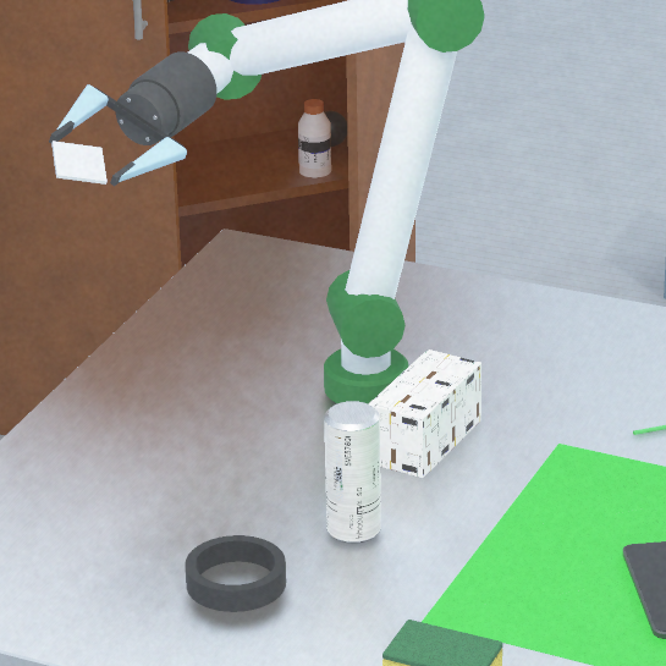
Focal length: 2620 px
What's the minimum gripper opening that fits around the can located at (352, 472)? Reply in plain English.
The physical width of the can located at (352, 472) comes out to 0.05 m.

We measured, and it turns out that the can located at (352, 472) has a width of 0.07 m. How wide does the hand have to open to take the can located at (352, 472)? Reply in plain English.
For the can located at (352, 472), the width is 0.07 m.

